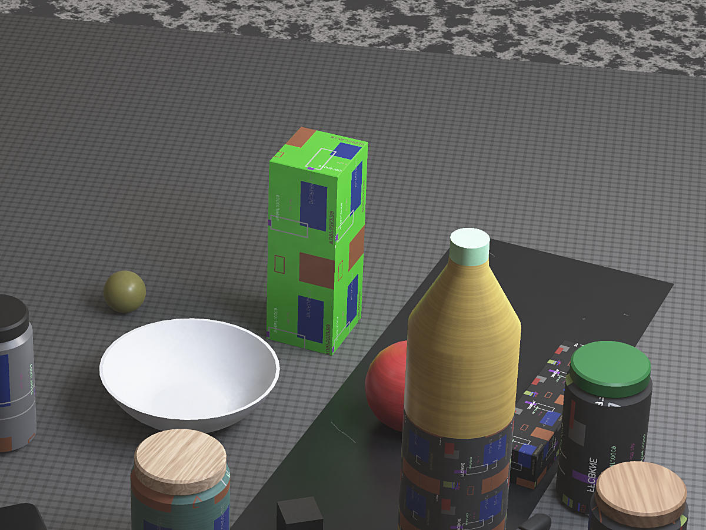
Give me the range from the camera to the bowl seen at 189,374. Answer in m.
2.35 meters
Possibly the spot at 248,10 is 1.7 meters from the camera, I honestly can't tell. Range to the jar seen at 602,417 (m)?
2.13 meters
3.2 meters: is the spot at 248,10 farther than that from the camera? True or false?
true
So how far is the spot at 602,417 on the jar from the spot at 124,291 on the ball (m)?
0.51 meters
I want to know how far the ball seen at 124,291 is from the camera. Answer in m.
2.41 meters
